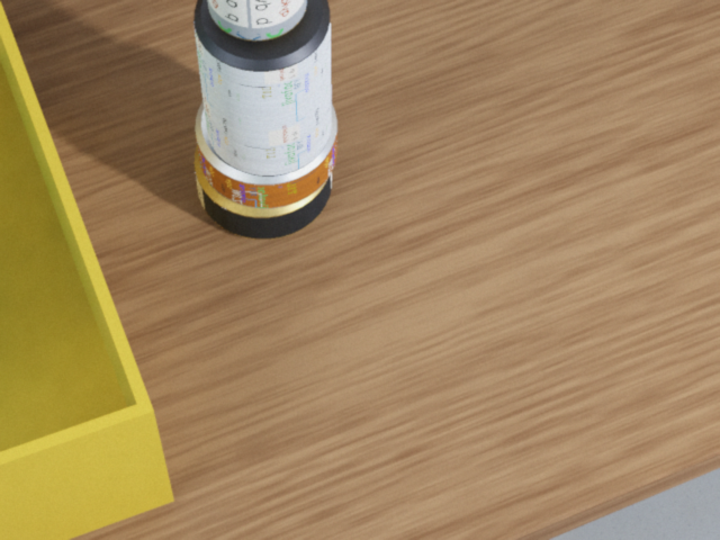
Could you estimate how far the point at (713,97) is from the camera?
The camera is 1.099 meters from the point at (713,97).
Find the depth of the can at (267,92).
The depth is 0.904 meters.
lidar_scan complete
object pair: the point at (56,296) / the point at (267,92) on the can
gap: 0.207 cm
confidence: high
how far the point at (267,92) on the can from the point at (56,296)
I think there's been a mix-up: it looks like 0.207 meters, not 0.207 cm.
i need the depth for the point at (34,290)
1.017 meters.
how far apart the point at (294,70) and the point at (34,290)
Roughly 0.236 meters.
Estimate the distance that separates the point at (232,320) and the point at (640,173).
They're about 0.278 meters apart.
